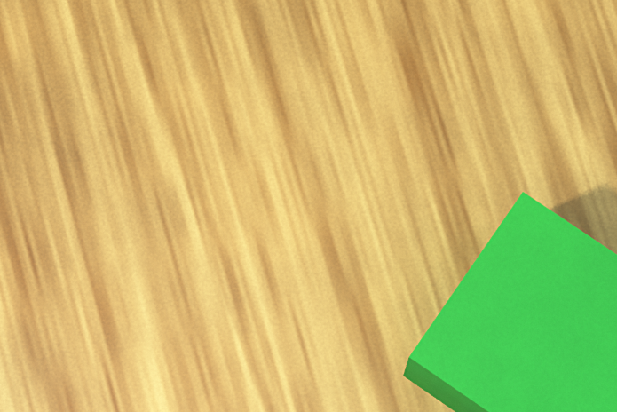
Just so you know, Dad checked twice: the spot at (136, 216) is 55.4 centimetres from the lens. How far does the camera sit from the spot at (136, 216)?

The z-distance from the camera to the spot at (136, 216) is 55.4 centimetres.

